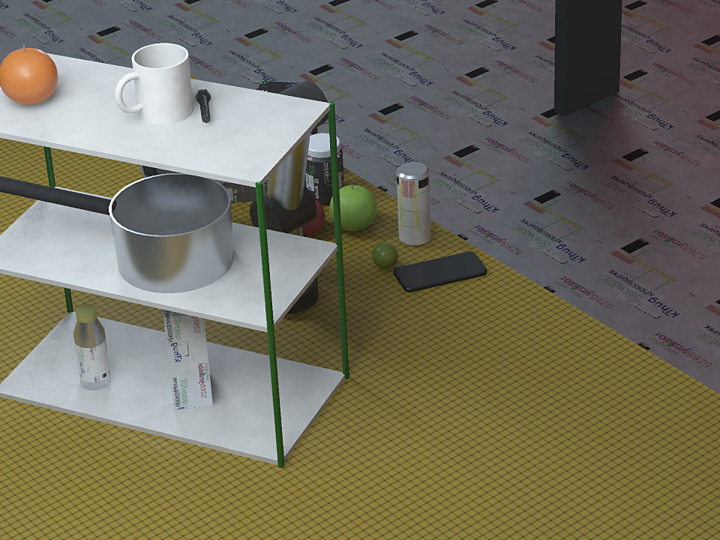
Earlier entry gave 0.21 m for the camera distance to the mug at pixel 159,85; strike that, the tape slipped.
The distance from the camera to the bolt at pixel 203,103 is 2.84 m.
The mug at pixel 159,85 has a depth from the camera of 2.79 m.
